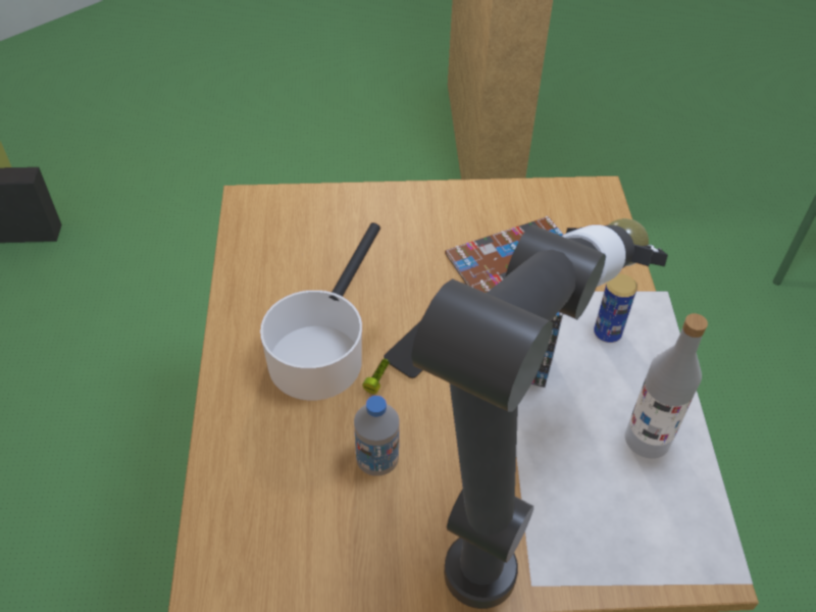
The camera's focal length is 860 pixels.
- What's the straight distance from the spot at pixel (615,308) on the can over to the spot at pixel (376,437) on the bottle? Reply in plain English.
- About 49 centimeters, straight-line.
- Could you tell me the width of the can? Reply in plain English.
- Just about 5 centimeters.
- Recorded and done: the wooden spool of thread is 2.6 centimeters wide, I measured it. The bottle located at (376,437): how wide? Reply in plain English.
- Approximately 6 centimeters.
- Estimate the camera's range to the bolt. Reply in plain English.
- The depth is 145 centimeters.
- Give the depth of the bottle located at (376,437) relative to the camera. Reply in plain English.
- About 129 centimeters.
